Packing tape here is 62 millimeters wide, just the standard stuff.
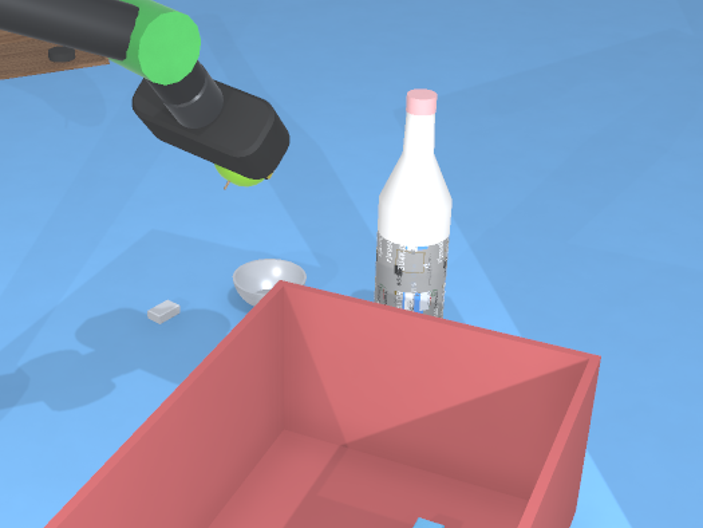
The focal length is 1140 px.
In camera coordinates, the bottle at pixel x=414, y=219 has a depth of 1158 millimeters.
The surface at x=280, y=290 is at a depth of 1051 millimeters.
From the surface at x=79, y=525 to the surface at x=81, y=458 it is 307 millimeters.
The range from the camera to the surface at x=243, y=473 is 1060 millimeters.
